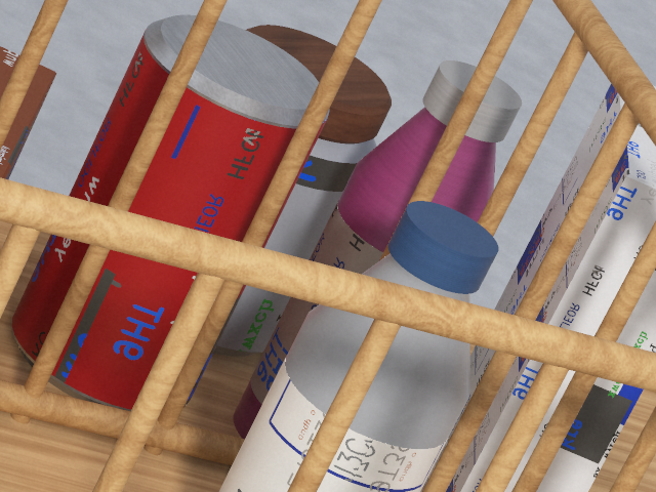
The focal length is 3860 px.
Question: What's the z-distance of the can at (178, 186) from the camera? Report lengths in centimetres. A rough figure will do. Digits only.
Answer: 124

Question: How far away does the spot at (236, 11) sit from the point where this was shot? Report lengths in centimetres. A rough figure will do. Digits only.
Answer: 424

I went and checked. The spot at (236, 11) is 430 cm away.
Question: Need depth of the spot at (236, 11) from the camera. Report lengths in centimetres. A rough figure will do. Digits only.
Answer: 430

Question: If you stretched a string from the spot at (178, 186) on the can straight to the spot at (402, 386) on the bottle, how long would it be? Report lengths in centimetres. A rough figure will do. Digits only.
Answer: 15

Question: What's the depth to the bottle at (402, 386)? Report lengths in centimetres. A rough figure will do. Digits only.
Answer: 114

